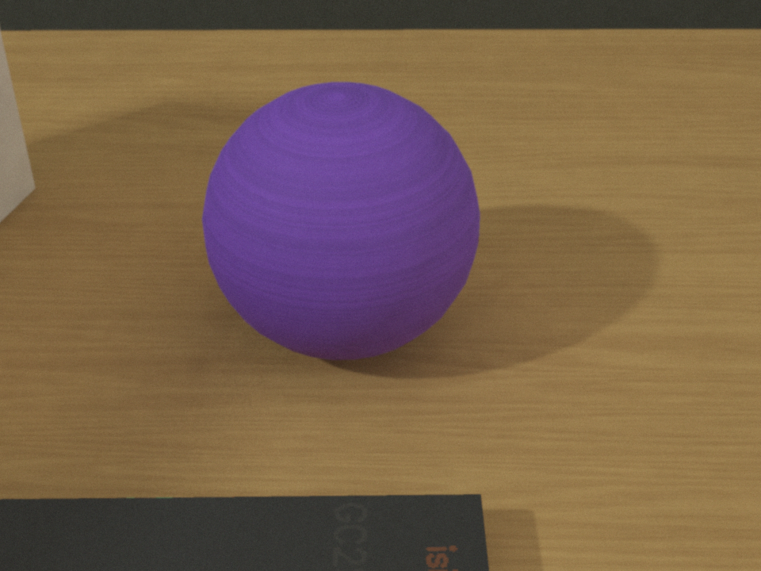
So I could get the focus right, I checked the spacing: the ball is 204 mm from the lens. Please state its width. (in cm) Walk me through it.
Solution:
Distance from the camera = 20.4 cm (as stated)
Edge pixels: (222, 290), (459, 152)
Size in pixels = √((459 - 222)² + (290 - 152)²) = 274 px
Focal length ≈ 1120 px
True size = distance from the camera · size in pixels / focal length = 20.4 · 274 / 1120 = 5.0 cm
